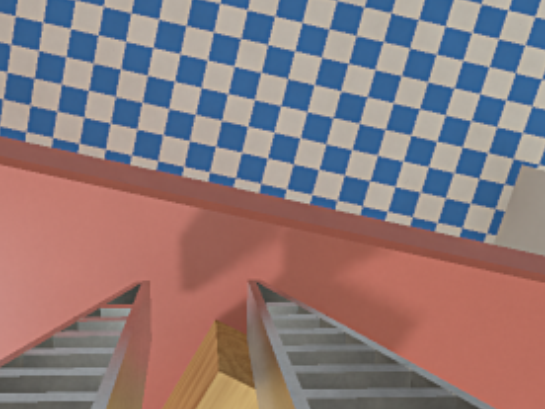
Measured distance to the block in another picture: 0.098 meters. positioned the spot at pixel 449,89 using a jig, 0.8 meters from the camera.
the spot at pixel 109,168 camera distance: 0.14 meters
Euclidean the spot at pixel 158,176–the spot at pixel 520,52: 0.8 meters
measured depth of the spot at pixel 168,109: 0.74 meters
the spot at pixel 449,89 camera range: 0.8 meters
